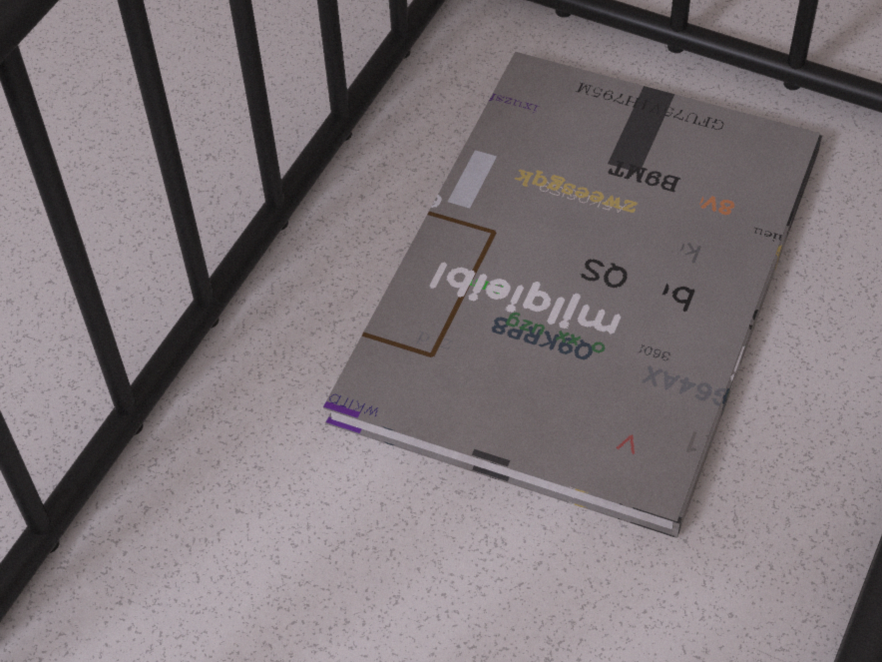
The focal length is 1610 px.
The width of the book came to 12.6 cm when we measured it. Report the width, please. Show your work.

Actual size = 12.6 cm (from the question)
No estimate is needed, so the answer is 12.6 cm.
